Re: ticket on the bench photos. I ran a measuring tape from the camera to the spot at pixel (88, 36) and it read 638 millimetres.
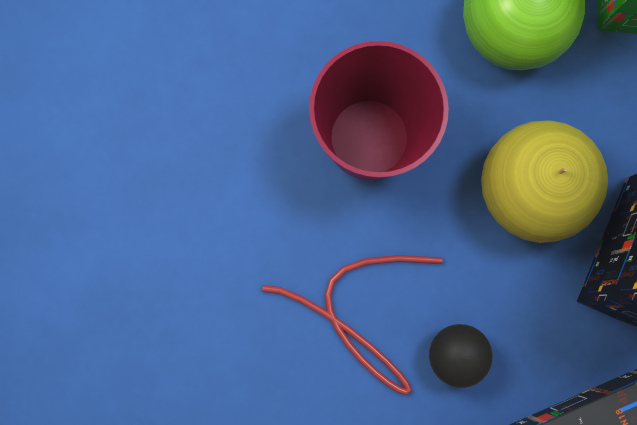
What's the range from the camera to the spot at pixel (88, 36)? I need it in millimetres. 638 millimetres.
